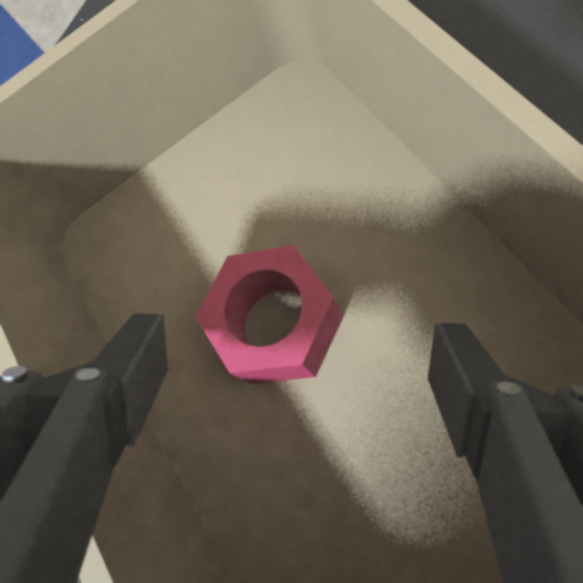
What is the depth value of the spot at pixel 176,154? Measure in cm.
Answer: Around 22.4 centimetres
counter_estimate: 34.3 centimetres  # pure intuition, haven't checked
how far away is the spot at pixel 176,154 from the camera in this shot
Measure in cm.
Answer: Around 22.4 centimetres
